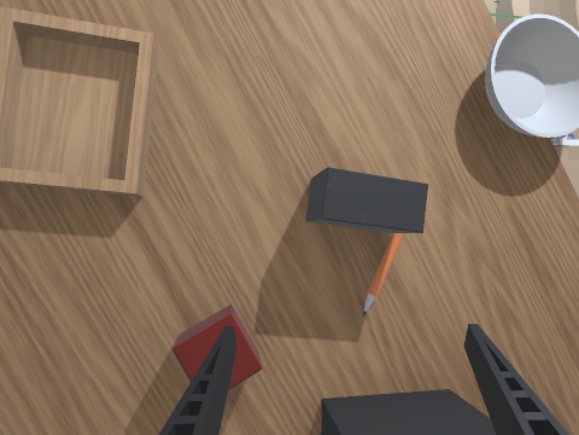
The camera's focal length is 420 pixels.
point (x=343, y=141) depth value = 30.7 cm.
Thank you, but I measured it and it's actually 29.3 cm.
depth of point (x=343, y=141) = 29.3 cm.
